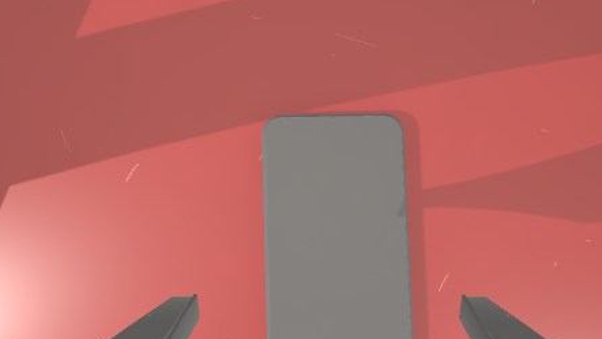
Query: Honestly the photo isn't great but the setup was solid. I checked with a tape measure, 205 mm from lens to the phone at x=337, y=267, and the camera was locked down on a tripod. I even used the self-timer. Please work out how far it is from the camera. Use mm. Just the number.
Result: 205
